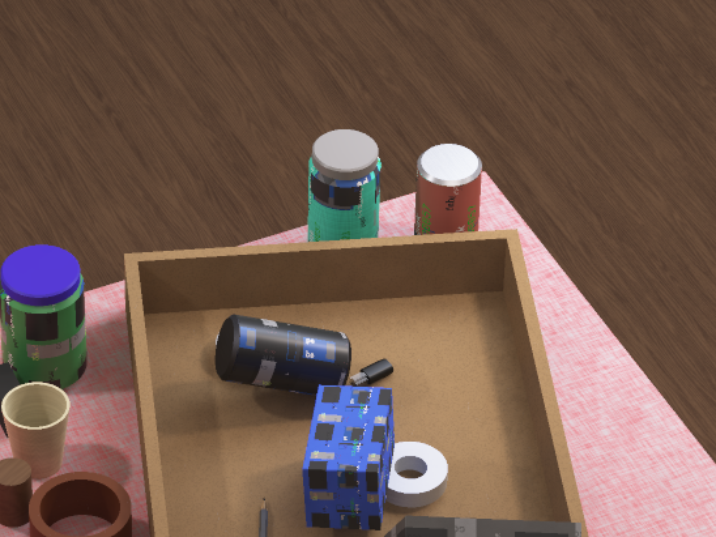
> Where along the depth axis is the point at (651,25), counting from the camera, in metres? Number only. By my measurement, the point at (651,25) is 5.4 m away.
5.4
